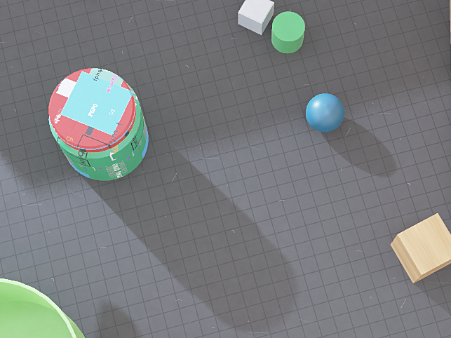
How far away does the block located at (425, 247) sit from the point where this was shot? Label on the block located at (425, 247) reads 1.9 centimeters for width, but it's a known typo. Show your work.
Real span ≈ 5.7 cm
Edge pixels: (401, 262), (449, 233)
Apparent span = √((449 − 401)² + (262 − 233)²) = 56 px
Focal length ≈ 920 px
Distance from the camera = focal length × real span ÷ apparent span = 920 × 5.7 ÷ 56 = 93.6 cm
